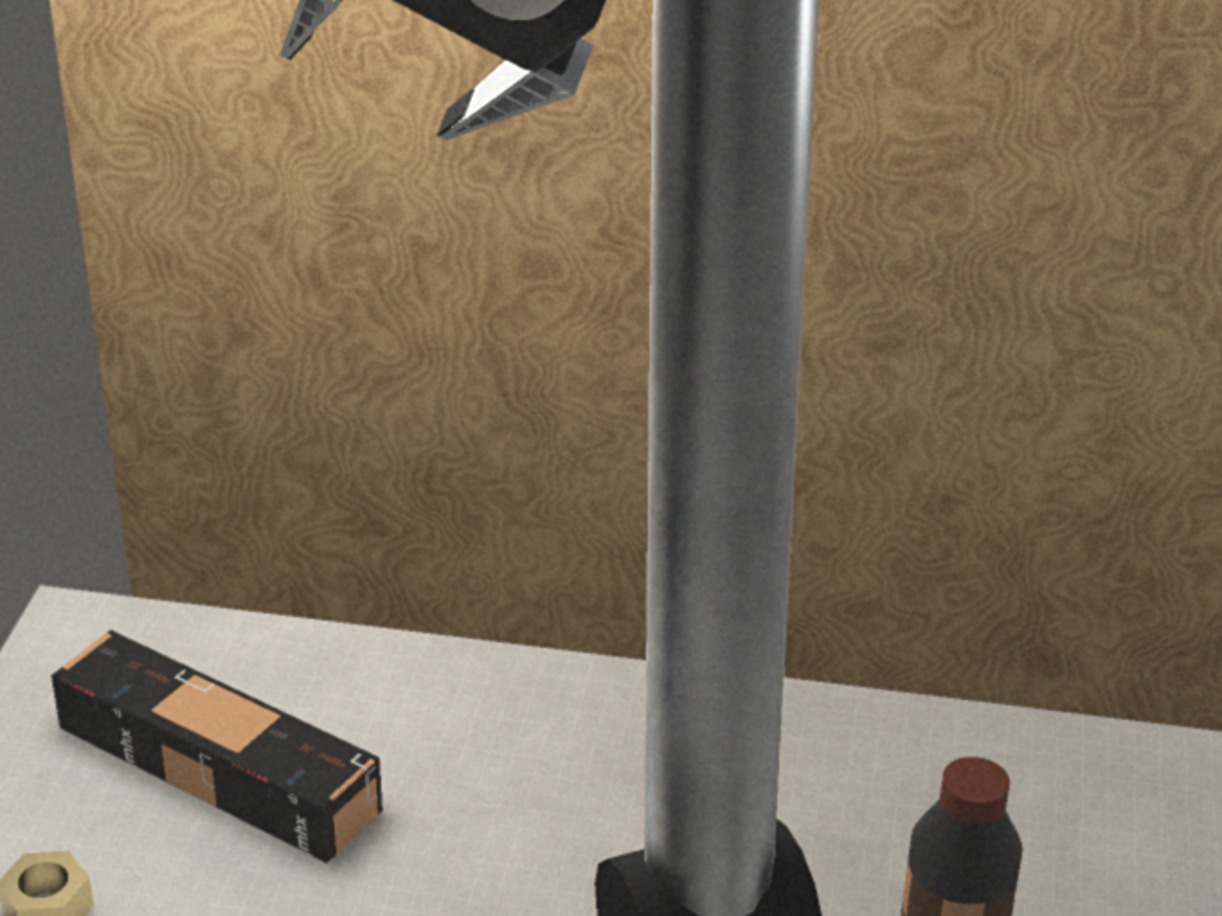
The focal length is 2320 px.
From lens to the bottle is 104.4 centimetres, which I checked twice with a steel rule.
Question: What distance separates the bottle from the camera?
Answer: 104.4 centimetres.

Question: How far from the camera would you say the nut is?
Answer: 111.7 centimetres.

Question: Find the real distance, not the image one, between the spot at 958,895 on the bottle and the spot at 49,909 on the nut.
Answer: 43.2 centimetres.

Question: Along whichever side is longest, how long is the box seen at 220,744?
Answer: 18.8 centimetres.

